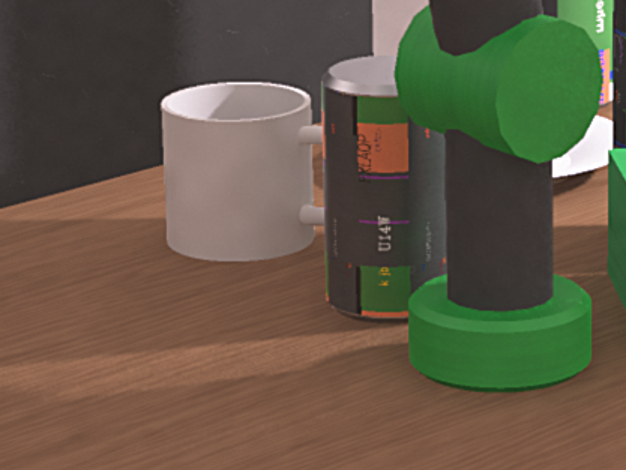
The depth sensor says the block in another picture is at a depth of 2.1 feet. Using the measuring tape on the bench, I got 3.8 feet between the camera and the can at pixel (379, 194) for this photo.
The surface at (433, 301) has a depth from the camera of 3.7 feet.
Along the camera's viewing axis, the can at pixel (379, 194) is 3.8 feet out.
